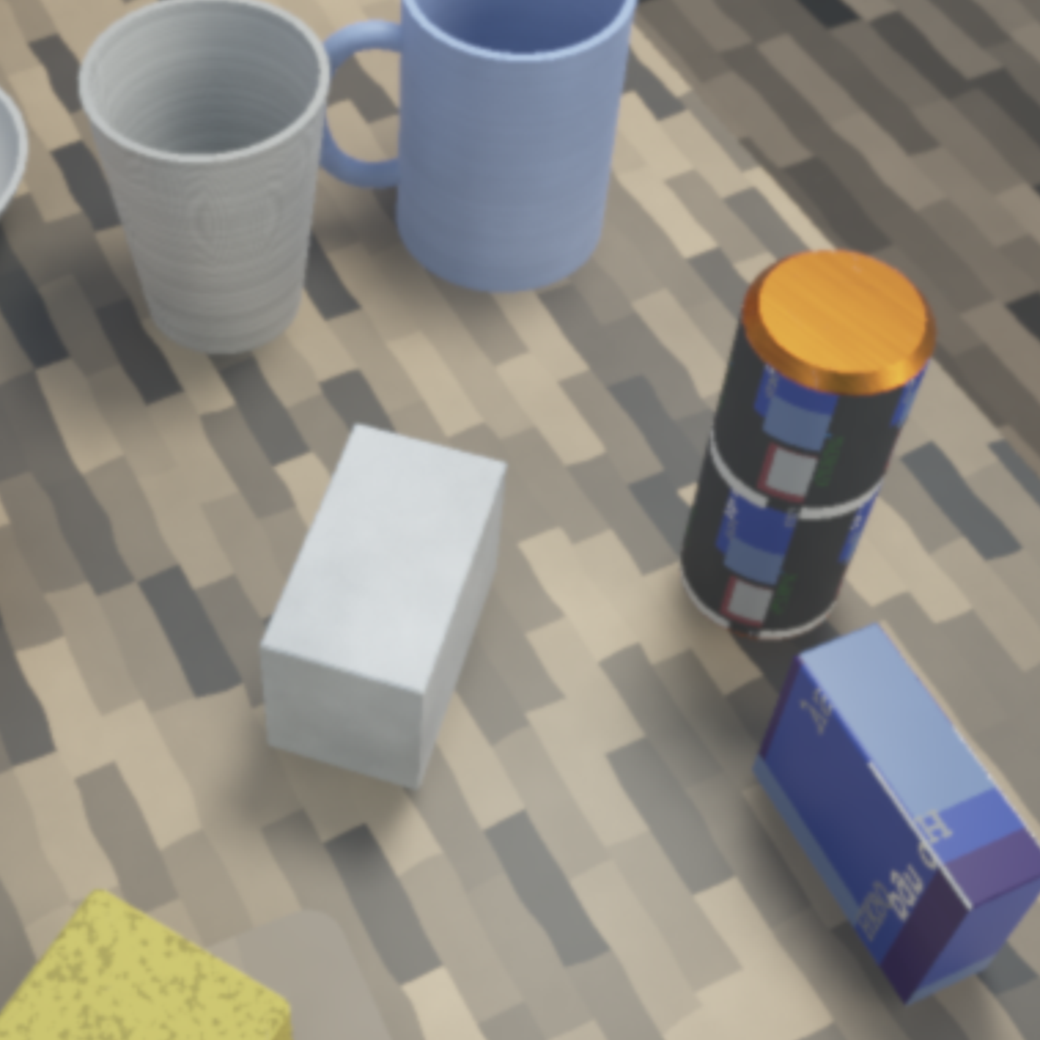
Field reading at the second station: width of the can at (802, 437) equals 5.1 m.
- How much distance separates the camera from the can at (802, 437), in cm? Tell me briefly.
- 50 centimeters, roughly.
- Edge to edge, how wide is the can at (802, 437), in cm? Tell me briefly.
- About 5.1 centimeters, going by the photo. Is 5.1 m a typo?
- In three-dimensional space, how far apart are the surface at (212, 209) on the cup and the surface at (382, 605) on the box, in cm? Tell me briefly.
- Approximately 15.2 centimeters.
